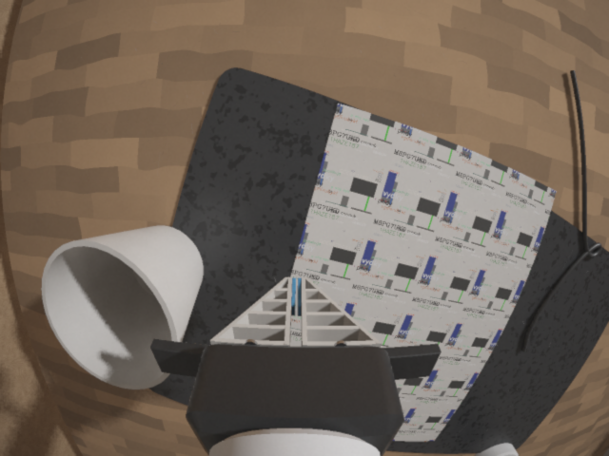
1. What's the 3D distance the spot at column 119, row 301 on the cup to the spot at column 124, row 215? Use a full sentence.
The distance from the spot at column 119, row 301 on the cup to the spot at column 124, row 215 is 68 mm.
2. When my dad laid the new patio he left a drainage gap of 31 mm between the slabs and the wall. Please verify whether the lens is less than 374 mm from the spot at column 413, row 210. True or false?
true
